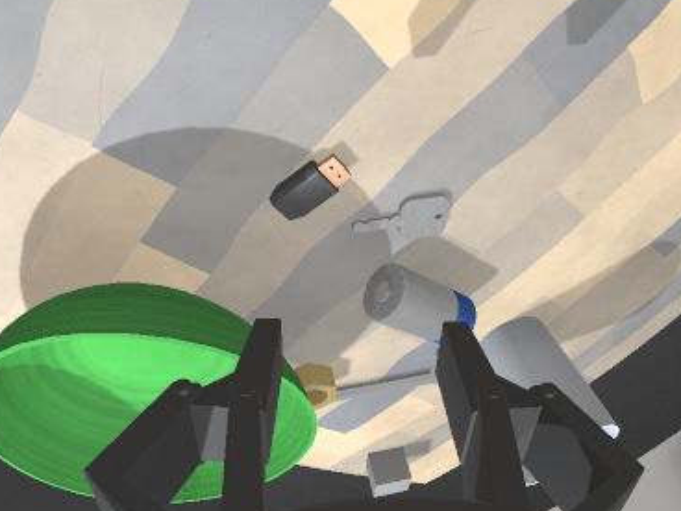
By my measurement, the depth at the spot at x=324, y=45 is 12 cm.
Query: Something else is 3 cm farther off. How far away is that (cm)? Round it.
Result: 15 cm.
